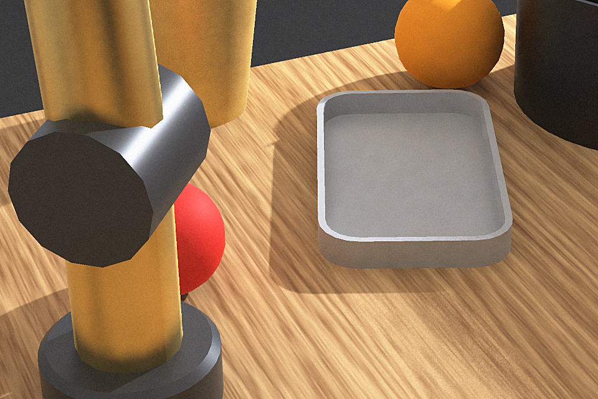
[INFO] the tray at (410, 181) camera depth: 89.8 cm
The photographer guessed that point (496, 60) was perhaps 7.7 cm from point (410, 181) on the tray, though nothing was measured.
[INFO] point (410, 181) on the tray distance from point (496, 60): 13.4 cm
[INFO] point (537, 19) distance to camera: 92.6 cm
